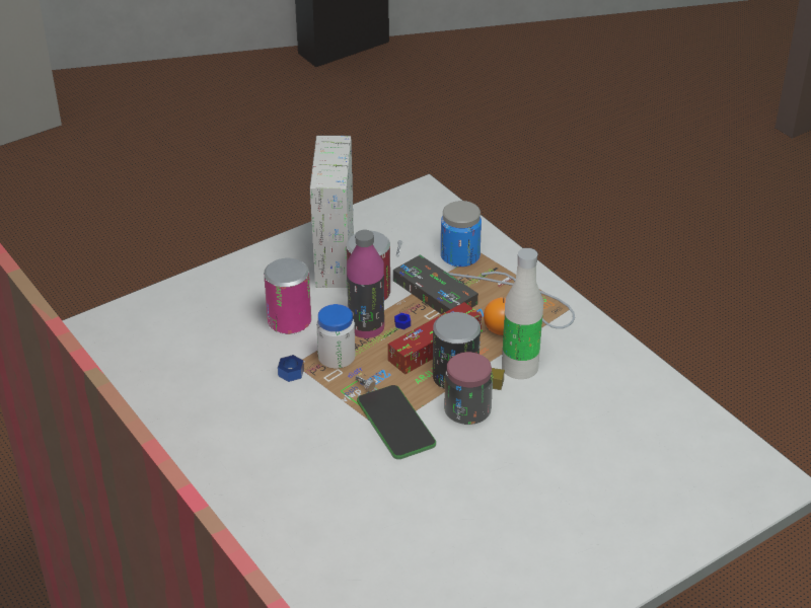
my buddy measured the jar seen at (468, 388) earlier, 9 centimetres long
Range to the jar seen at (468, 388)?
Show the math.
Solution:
Actual size = 9.0 cm (from the question)
Edge pixels: (468, 353), (468, 424)
Size in pixels = 424 - 353 = 71 px
Focal length ~ 1430 px
Depth = focal length * actual size / size in pixels = 1430 * 9.0 / 71 = 181.3 cm
